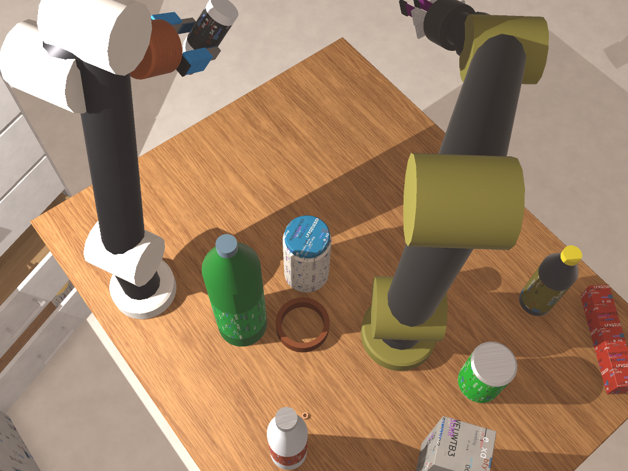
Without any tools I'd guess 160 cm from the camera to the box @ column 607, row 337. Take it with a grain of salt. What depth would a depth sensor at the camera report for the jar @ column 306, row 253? 112.4 cm
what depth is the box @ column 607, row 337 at 117.9 cm
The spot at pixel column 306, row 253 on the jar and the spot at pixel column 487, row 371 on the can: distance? 34.3 cm
